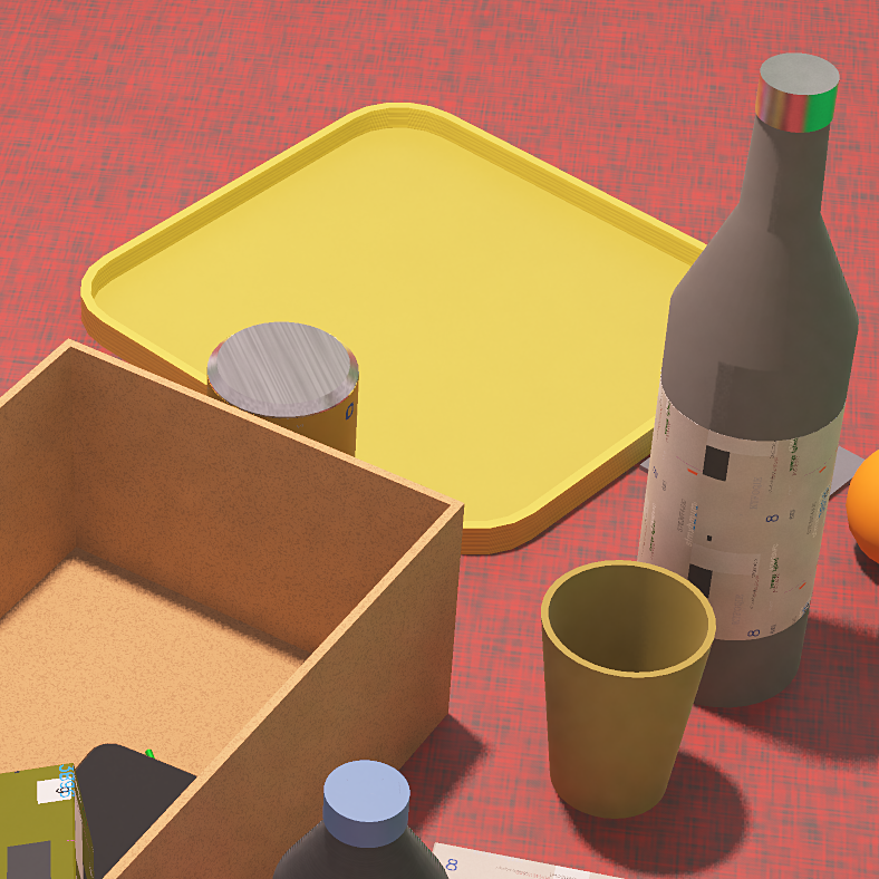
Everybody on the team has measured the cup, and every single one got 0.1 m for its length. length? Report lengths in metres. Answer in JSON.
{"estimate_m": 0.1}
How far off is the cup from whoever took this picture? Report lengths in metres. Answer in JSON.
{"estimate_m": 1.16}
